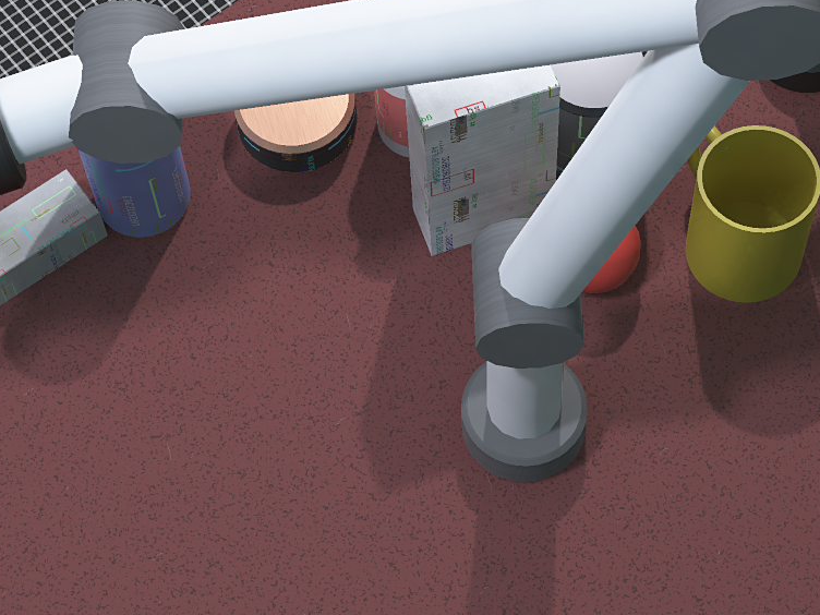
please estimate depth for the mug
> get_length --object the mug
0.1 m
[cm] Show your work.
Actual span = 10.0 cm (given)
Edge pixels: (752, 301), (754, 126)
Span in the image = sqrt((754 - 752)^2 + (301 - 126)^2) = 175 px
Focal length ≈ 2220 px
Distance from the camera = focal length * actual span / span in the image = 2220 * 10.0 / 175 = 126.9 cm
